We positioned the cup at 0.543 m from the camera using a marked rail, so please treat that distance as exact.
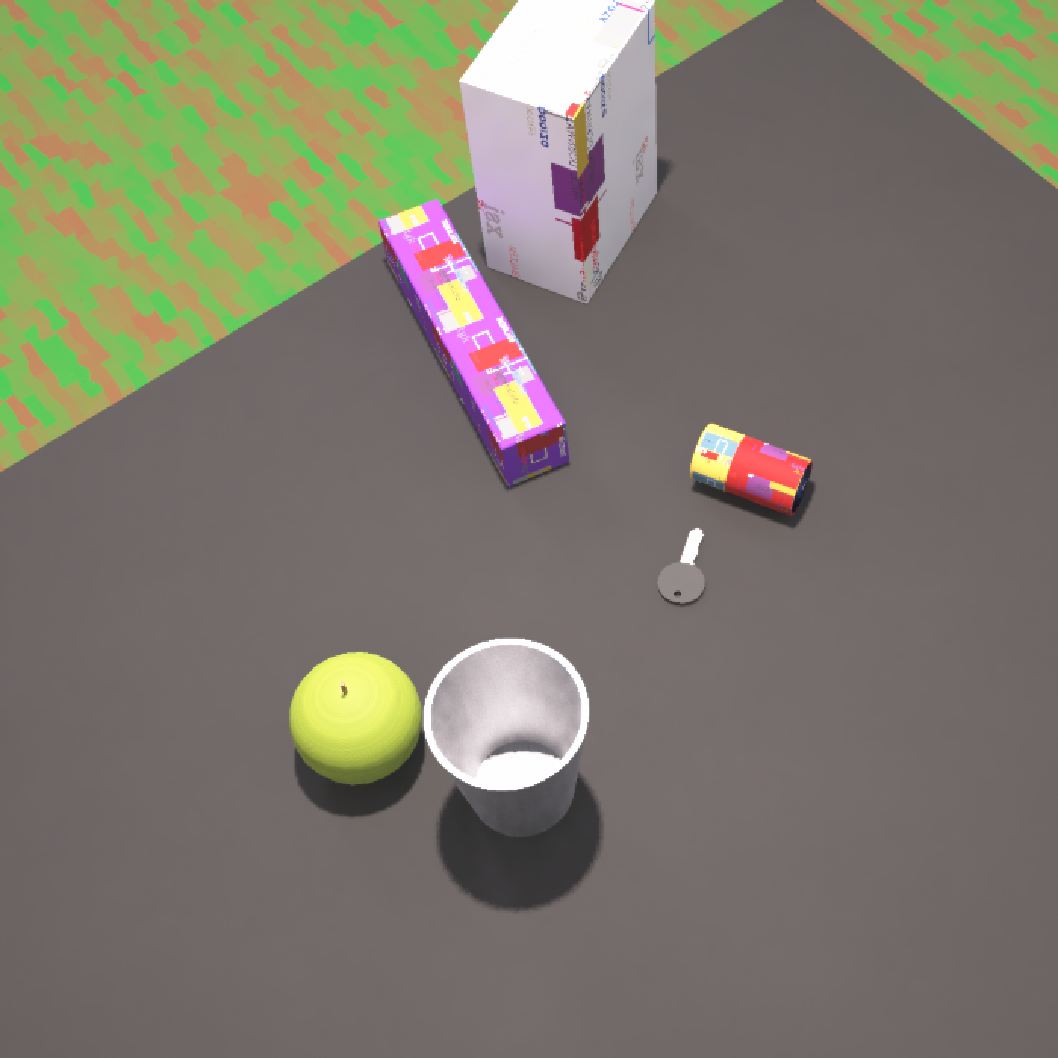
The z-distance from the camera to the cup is 0.543 m.
